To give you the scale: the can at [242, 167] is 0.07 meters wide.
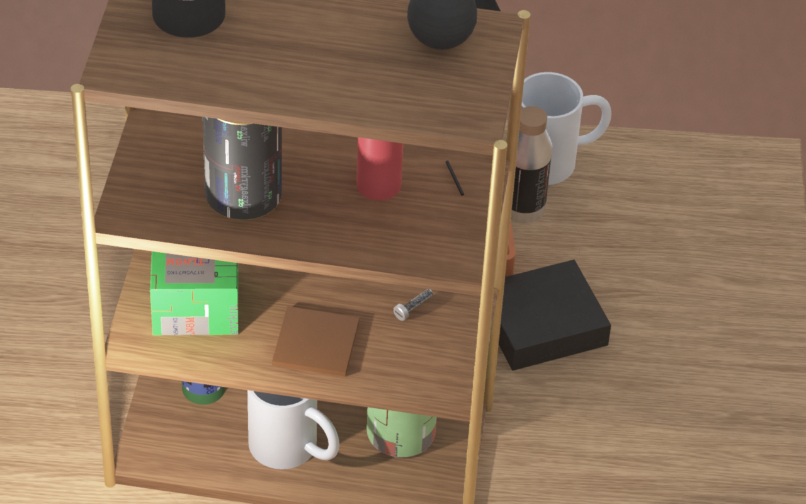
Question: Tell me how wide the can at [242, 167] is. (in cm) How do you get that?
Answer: Physical size ~ 7.0 cm, as given
So the width is 7.0 cm.
